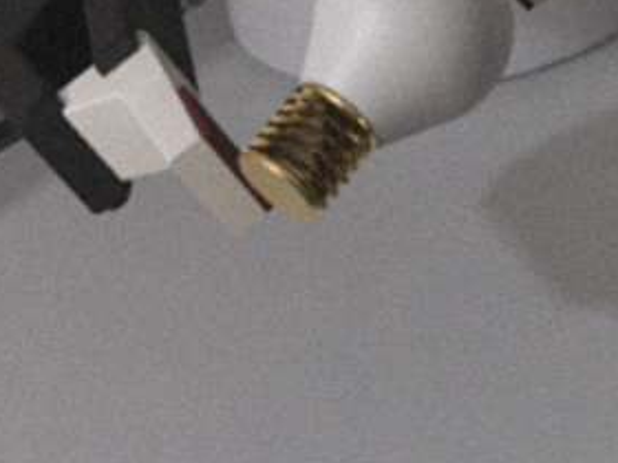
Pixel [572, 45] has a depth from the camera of 24.1 inches.
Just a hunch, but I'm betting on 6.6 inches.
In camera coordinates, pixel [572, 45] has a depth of 24.1 inches.
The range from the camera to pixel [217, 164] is 12.1 inches.
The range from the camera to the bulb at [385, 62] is 11.6 inches.
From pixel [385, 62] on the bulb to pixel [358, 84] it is 0.2 inches.
